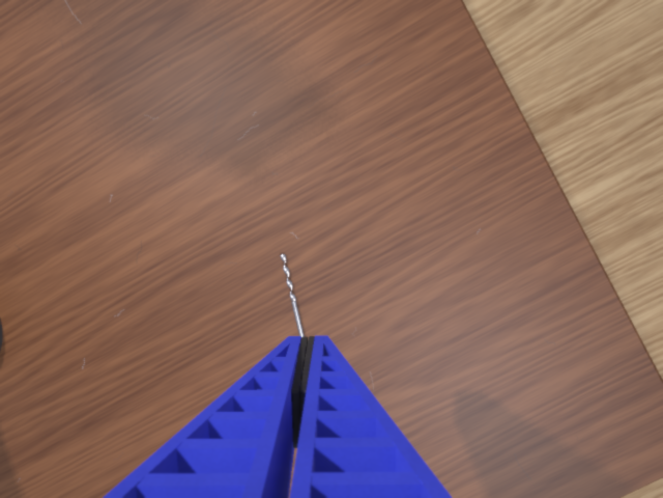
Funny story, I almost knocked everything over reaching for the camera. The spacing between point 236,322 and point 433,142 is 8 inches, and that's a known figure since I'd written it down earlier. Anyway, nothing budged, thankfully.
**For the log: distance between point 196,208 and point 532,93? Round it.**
35 inches

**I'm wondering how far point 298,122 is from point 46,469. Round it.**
14 inches

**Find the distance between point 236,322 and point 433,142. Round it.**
8 inches

